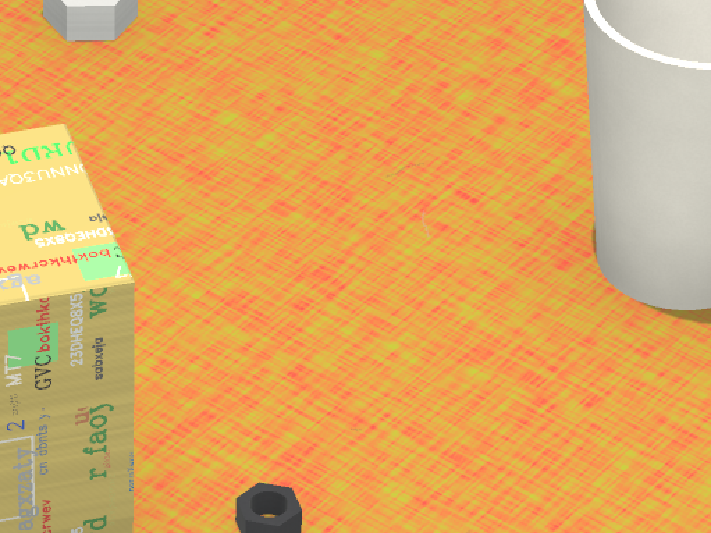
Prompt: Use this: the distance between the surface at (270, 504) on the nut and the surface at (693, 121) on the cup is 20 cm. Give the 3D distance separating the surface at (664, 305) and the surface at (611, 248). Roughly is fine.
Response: I get 3 cm.

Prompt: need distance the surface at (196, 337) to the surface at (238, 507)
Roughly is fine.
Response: 10 cm

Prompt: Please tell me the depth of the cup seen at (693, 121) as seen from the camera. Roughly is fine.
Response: The camera is 162 cm from the cup seen at (693, 121).

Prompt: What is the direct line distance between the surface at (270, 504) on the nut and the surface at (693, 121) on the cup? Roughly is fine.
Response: Straight line: 20 cm.

